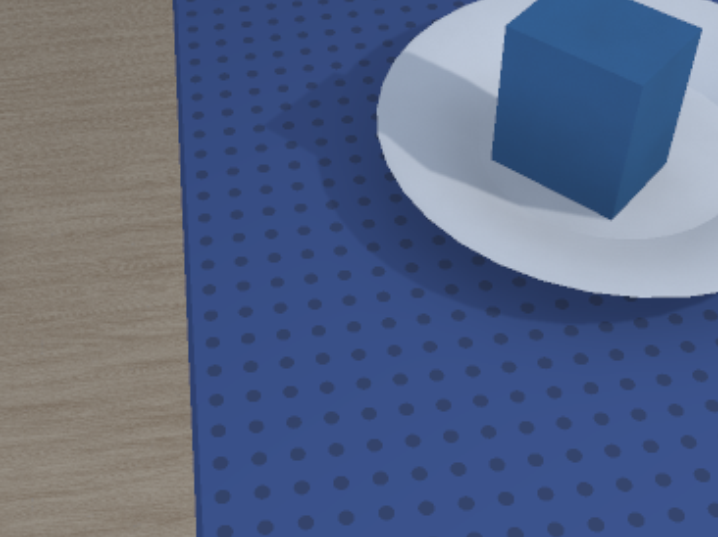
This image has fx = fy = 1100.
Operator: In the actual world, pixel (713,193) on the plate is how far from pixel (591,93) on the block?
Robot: roughly 0.067 m
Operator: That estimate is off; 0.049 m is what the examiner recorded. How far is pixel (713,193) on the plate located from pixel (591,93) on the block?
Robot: 0.049 m
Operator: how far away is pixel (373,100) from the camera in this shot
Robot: roughly 0.309 m
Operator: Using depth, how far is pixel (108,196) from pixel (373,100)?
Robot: roughly 0.861 m
